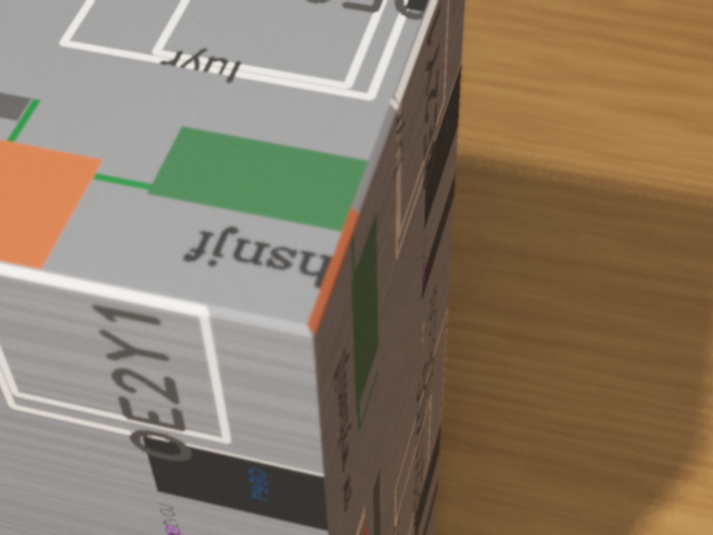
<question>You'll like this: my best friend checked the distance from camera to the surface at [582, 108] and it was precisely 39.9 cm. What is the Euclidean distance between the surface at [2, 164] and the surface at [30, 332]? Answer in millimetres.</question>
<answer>18 millimeters</answer>
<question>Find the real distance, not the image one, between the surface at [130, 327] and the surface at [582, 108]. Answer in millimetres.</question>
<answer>295 millimeters</answer>
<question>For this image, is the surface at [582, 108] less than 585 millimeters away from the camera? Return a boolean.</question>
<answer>true</answer>
